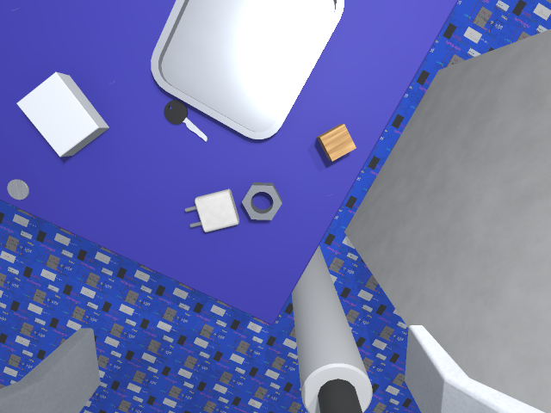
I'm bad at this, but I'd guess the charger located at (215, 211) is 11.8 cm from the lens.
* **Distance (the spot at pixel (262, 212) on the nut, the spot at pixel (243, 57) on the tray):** 16.6 cm
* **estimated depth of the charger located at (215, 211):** 37.6 cm
